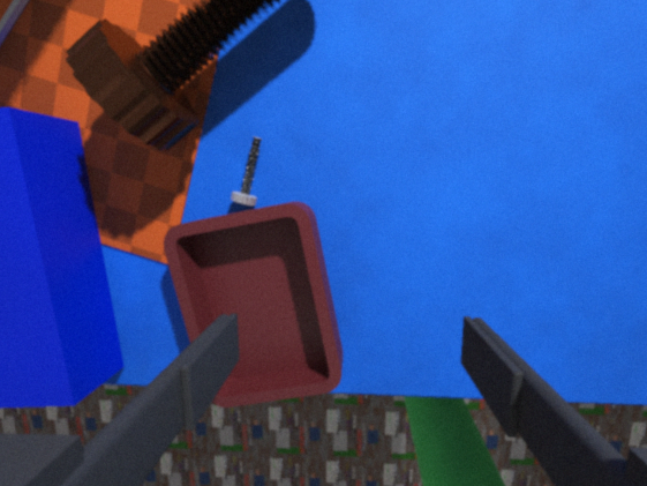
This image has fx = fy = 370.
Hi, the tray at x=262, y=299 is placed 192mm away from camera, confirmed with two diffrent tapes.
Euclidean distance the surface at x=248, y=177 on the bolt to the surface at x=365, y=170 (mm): 56
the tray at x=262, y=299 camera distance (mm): 192
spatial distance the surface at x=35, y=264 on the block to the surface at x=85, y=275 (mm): 25
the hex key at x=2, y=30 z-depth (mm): 180
